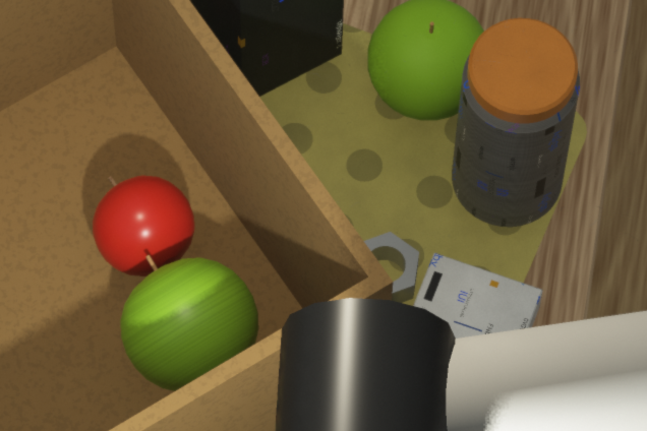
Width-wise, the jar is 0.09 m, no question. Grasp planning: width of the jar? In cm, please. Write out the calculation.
True span: about 9.0 cm (as stated)
There's nothing to calculate: the width is 9.0 cm.
